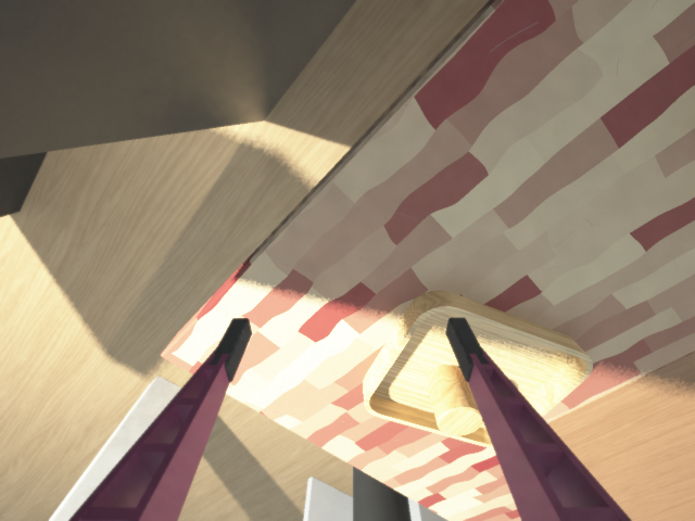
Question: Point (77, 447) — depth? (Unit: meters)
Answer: 1.859 m

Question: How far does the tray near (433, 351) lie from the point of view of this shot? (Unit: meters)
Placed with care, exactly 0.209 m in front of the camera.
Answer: 0.209 m

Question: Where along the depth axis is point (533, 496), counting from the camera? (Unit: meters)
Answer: 0.062 m

